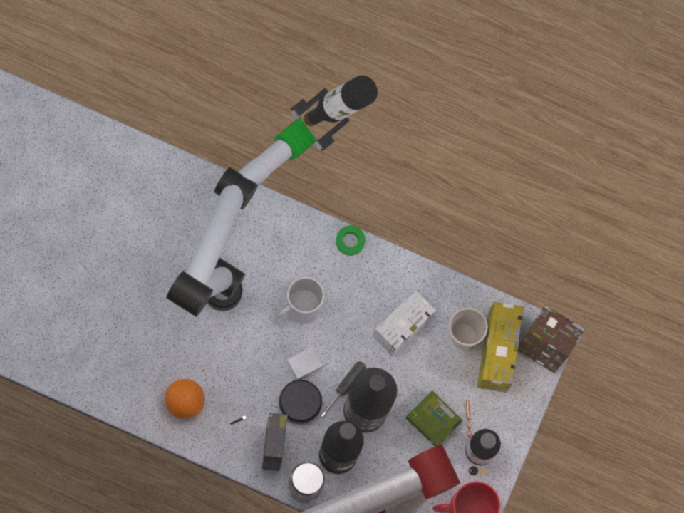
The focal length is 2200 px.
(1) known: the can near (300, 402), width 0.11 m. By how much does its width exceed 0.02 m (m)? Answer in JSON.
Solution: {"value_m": 0.09}
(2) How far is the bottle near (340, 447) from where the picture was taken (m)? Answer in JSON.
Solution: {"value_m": 5.38}
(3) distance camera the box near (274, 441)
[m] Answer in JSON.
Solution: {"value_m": 5.44}
